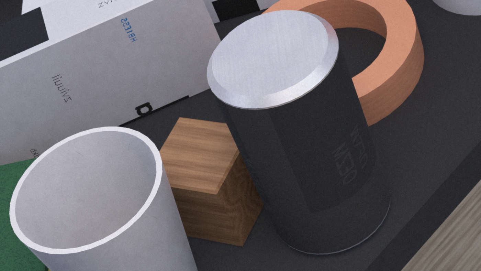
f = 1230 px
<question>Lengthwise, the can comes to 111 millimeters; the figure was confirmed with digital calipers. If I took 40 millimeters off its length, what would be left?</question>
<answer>71 millimeters</answer>
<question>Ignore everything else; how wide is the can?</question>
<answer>About 54 millimeters</answer>
